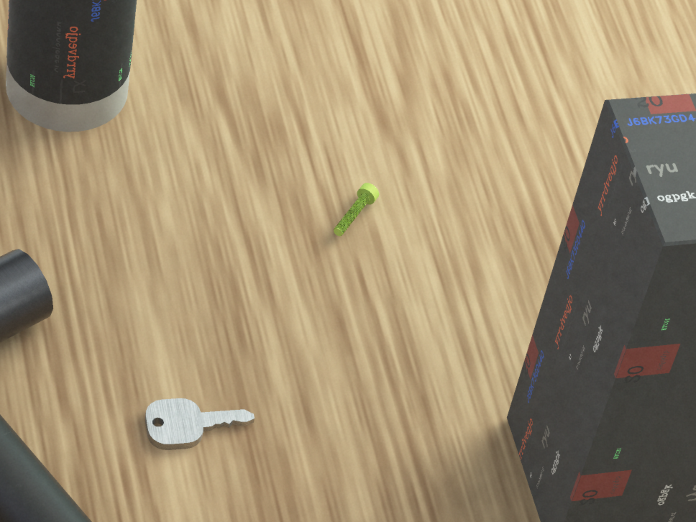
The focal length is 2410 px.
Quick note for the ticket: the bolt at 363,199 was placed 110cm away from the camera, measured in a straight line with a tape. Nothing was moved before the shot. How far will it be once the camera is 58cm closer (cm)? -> 52
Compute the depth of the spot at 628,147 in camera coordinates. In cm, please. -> 87.3
